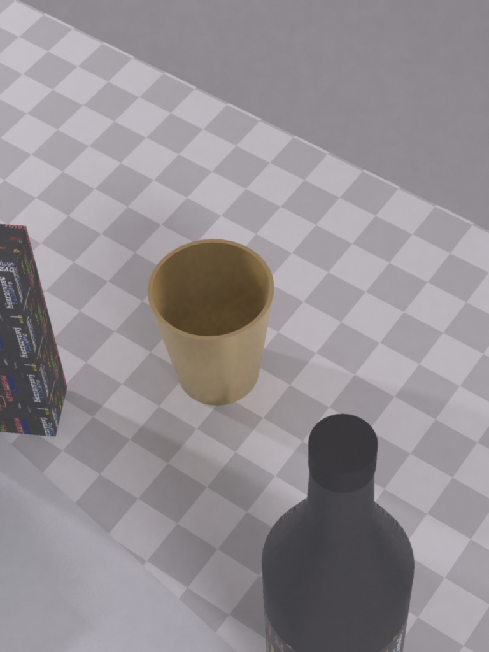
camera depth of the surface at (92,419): 96.1 cm
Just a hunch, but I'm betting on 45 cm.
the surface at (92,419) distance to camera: 96.1 cm
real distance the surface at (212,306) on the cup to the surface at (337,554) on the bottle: 35.7 cm
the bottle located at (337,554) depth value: 63.9 cm
